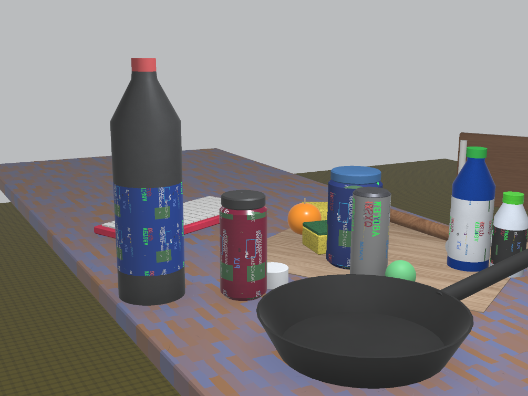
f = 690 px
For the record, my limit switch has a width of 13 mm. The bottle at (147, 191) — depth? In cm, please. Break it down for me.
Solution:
Physical size ≈ 8.5 cm
Edges: (113, 182), (182, 180)
Size in the image = √((182 − 113)² + (182 − 180)²) = 69 px
Distance from the camera = focal length × physical size / size in the image = 690 × 8.5 / 69 = 85.0 cm
